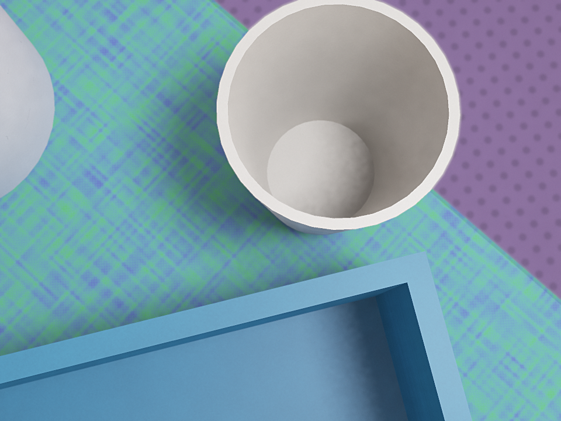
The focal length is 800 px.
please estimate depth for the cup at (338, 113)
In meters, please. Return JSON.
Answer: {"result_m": 0.294}
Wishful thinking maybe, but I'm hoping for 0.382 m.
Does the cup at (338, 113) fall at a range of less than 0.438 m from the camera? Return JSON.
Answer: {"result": true}
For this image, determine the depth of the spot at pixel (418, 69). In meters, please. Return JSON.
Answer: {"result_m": 0.231}
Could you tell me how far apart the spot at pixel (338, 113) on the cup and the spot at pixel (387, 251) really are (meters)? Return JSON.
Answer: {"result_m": 0.055}
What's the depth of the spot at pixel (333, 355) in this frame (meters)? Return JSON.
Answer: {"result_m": 0.29}
